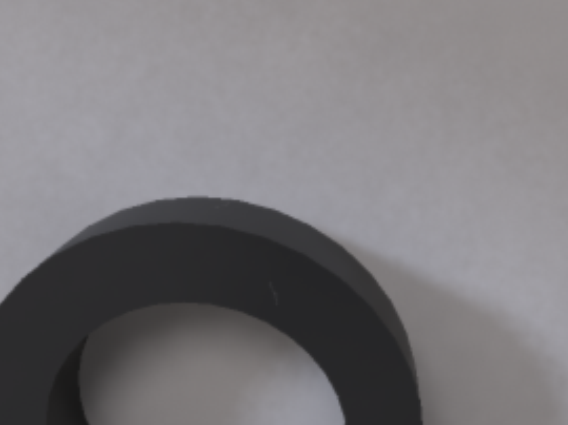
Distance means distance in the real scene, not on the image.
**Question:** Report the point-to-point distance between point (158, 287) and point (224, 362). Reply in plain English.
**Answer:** Around 4.1 centimetres, point to point.

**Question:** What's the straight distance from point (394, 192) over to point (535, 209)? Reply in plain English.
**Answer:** Somewhere around 3.6 centimetres.

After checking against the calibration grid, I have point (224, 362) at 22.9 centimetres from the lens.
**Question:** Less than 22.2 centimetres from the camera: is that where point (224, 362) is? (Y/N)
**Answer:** N

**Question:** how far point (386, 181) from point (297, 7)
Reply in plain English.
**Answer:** 5 centimetres

